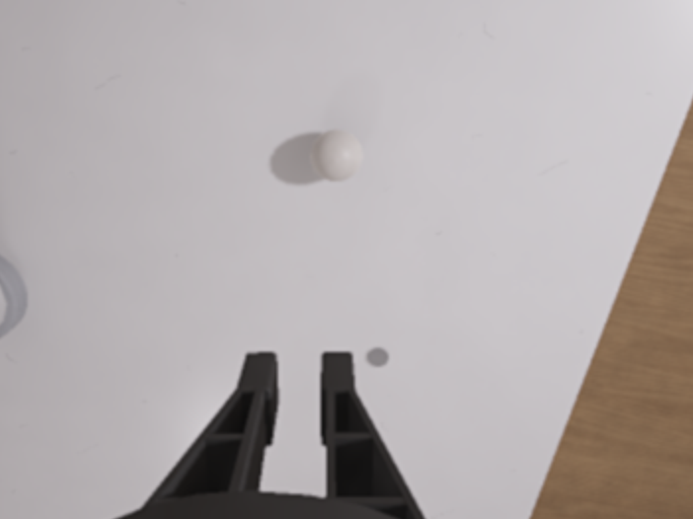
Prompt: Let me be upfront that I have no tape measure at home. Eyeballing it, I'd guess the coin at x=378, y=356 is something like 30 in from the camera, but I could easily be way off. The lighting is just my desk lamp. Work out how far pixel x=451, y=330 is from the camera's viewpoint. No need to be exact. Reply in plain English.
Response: The camera is 22 in from pixel x=451, y=330.

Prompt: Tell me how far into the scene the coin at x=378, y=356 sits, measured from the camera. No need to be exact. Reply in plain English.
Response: The camera is 22 in from the coin at x=378, y=356.

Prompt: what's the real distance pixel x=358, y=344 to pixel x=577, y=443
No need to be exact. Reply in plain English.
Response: About 45 in.

